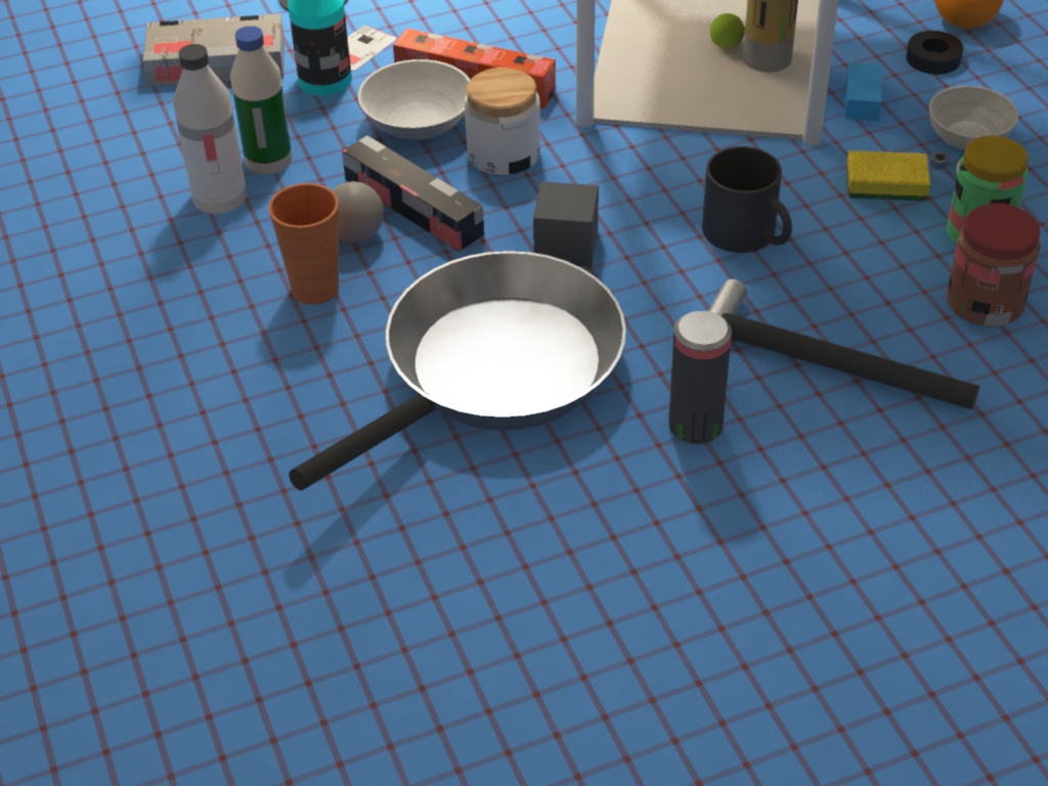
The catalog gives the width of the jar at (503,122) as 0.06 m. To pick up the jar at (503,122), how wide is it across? 0.06 m
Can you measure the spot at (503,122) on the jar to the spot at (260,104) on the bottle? 0.2 m
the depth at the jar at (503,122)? 1.38 m
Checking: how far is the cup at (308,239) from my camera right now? 1.26 m
